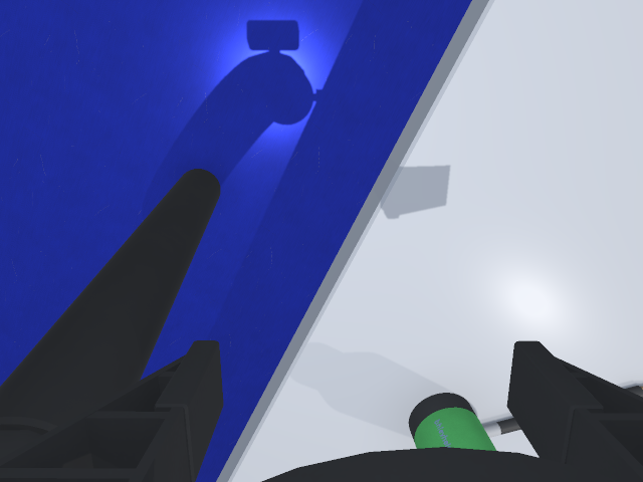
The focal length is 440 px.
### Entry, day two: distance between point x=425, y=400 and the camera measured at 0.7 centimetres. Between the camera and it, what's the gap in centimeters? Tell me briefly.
That 0.7 centimetres doesn't fit this picture. I'd estimate 31.6 centimetres.

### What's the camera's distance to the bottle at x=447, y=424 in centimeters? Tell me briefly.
That's 29.1 centimetres.

